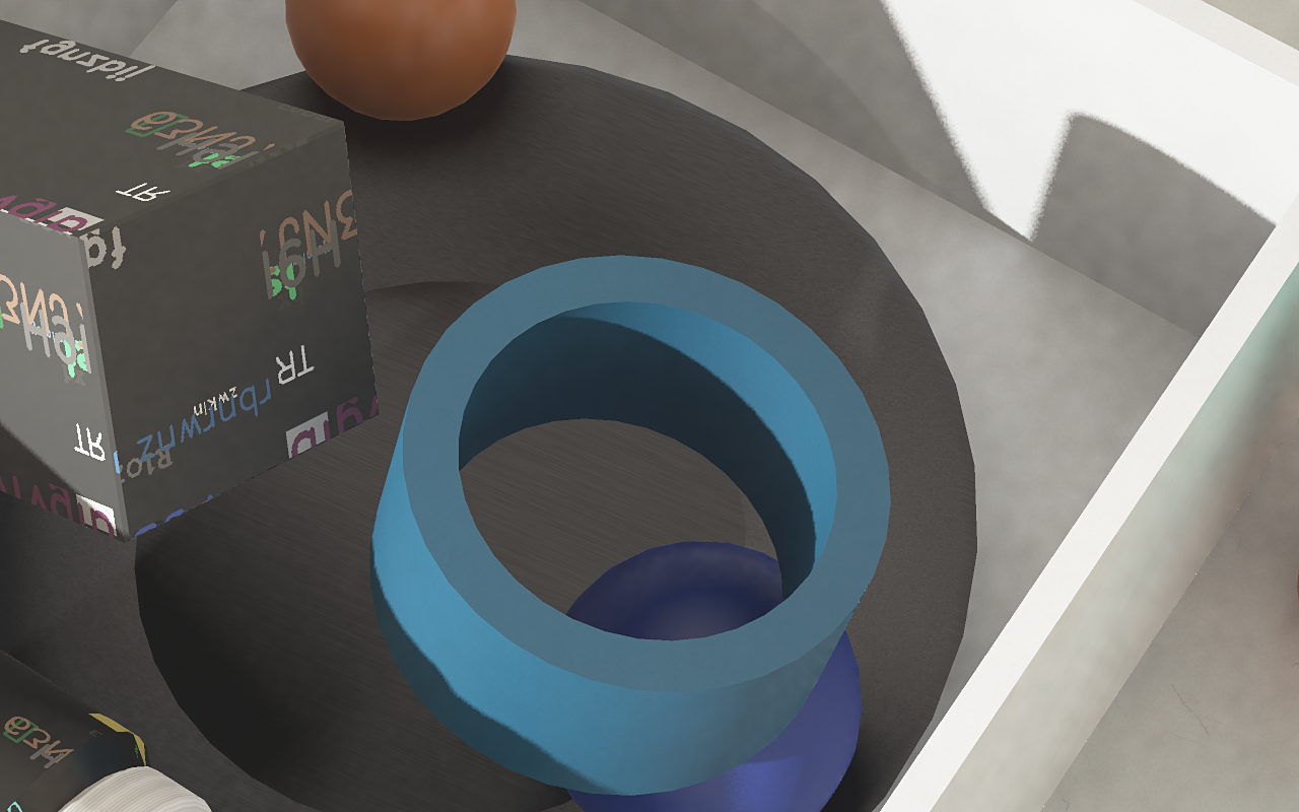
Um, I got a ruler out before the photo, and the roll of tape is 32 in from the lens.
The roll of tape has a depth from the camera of 32 in.
